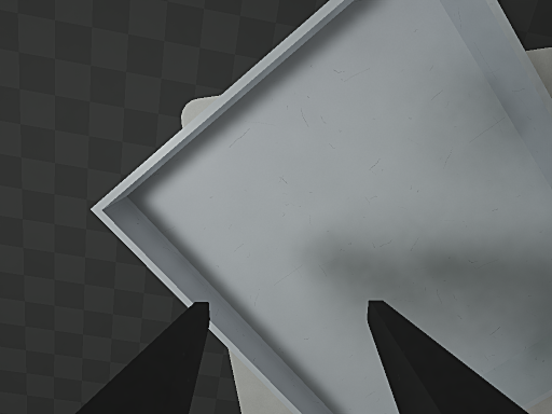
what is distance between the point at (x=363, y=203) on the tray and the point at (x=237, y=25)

Roughly 128mm

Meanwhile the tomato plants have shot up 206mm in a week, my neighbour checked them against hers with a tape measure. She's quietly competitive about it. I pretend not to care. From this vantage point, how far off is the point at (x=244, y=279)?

Roughly 229mm

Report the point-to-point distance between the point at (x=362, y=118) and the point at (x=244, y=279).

Roughly 128mm

